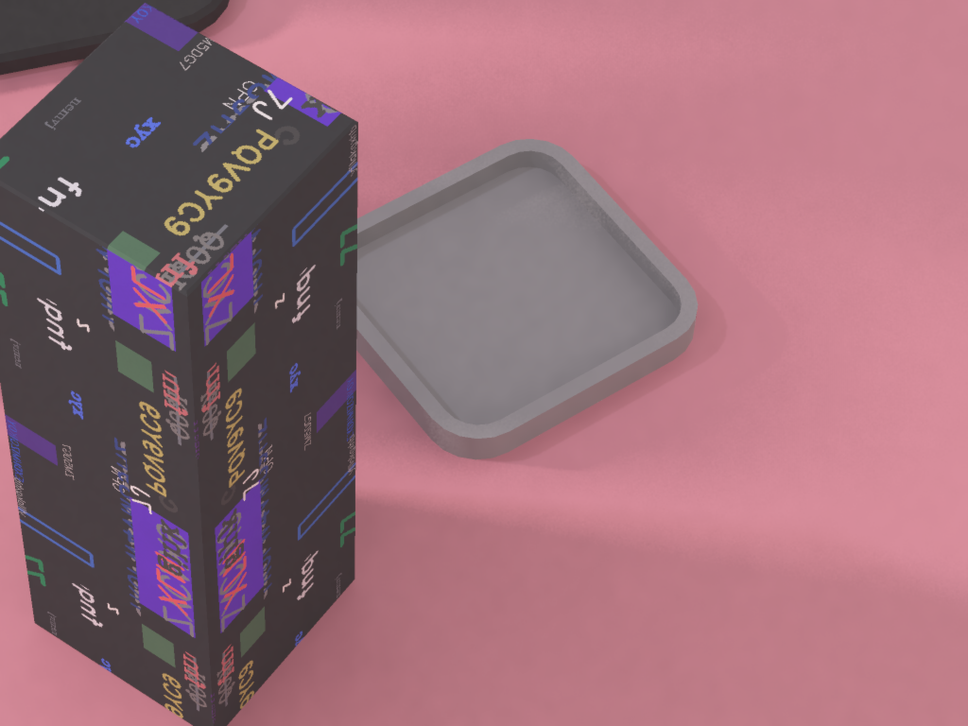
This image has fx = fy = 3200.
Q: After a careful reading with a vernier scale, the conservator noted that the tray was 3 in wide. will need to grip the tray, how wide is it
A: 3 in
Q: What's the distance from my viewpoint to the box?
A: 23 in
